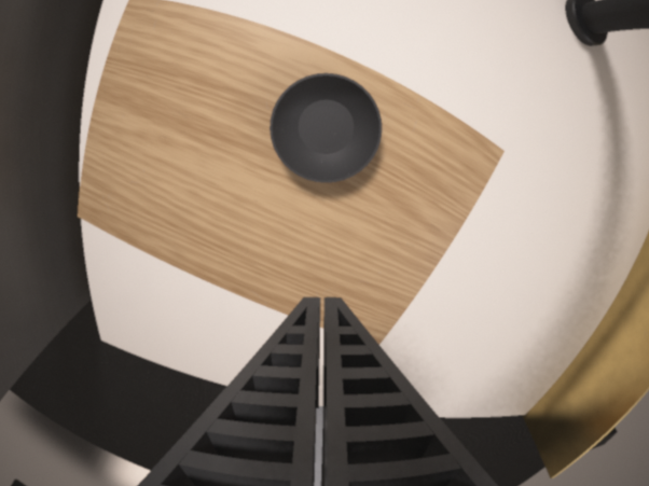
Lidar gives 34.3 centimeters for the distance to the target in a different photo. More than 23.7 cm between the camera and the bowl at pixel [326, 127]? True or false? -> true
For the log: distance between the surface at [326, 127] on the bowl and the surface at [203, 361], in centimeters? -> roughly 48.3 cm
